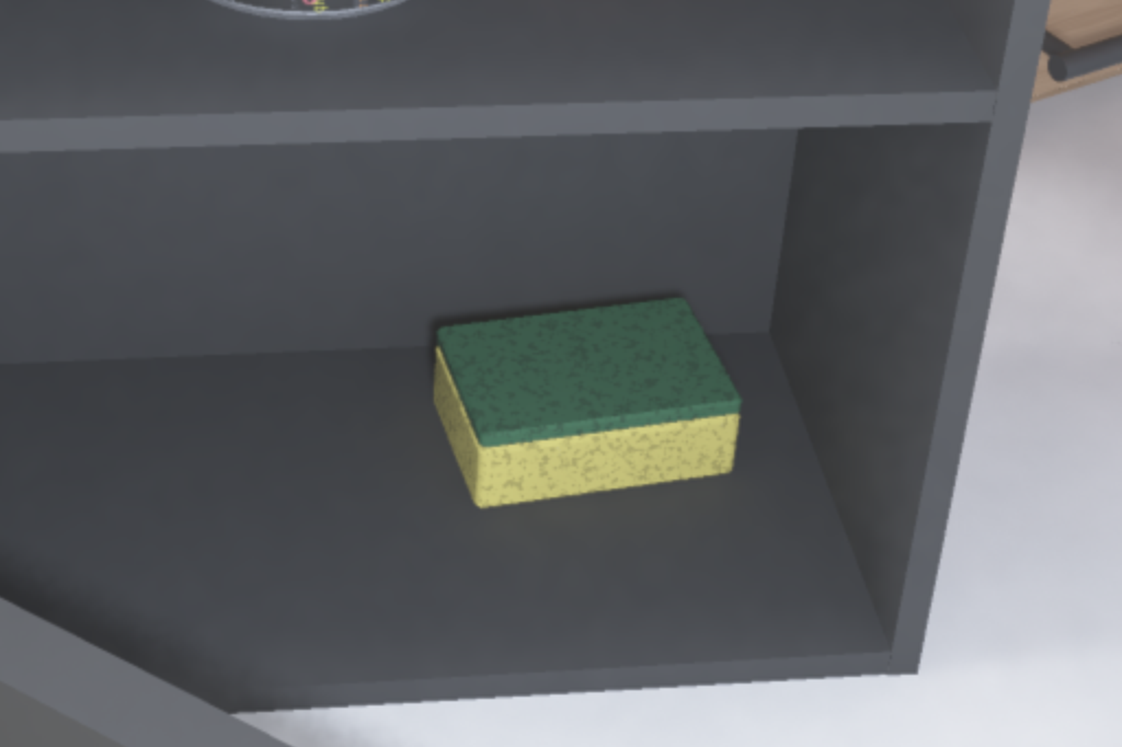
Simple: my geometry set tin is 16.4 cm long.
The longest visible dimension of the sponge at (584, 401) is 9.4 cm.
